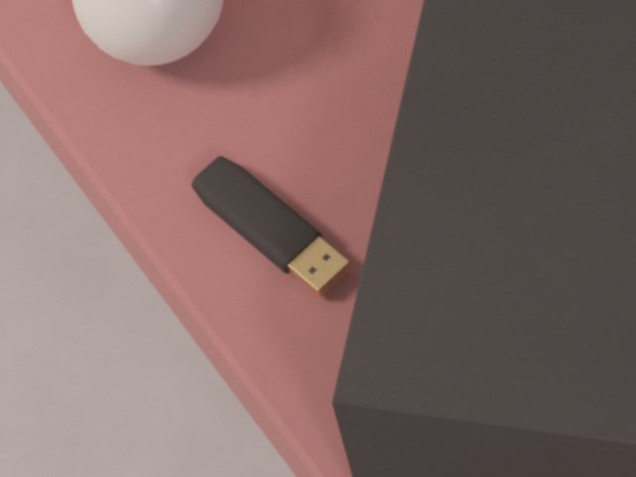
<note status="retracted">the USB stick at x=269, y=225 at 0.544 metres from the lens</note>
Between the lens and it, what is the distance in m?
0.814 metres
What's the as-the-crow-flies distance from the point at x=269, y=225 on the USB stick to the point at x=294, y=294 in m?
0.02 metres
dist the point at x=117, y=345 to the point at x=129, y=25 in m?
0.729 metres
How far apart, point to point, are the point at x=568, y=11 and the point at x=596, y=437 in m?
0.121 metres
